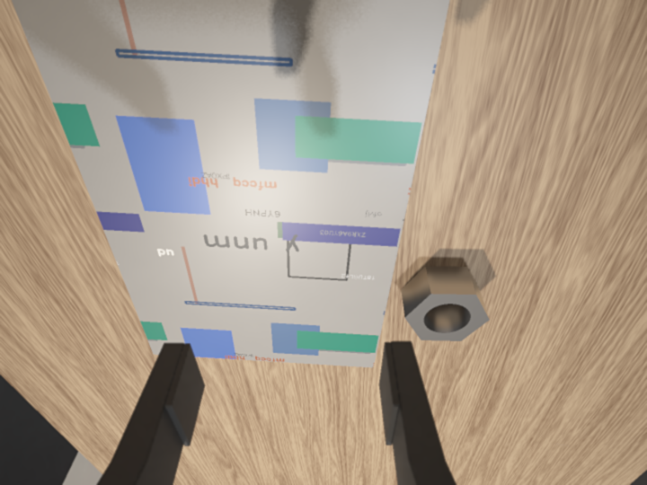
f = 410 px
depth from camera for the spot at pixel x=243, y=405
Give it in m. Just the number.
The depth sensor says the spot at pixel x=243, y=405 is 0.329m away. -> 0.329
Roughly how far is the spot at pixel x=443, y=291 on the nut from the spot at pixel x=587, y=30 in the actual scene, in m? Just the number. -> 0.121
